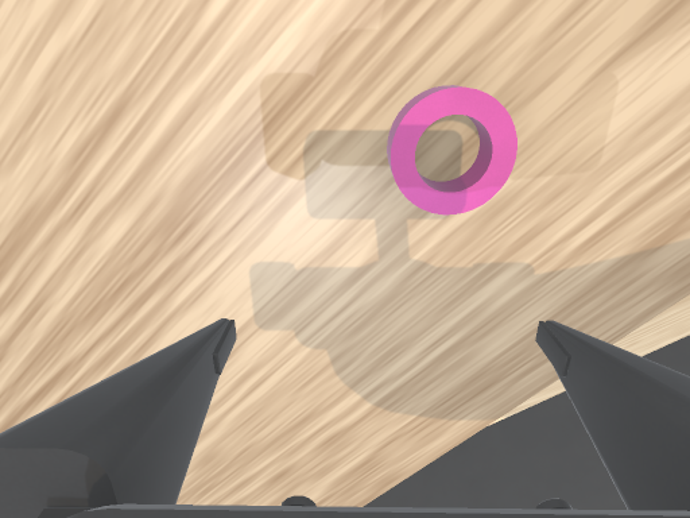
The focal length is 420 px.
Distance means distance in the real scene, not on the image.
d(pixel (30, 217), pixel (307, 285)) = 14.1 centimetres
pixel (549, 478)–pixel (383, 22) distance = 60.6 centimetres
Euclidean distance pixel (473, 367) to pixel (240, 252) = 14.6 centimetres
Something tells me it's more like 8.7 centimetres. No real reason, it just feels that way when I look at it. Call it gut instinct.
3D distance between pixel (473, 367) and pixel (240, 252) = 14.6 centimetres
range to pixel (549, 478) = 56.4 centimetres
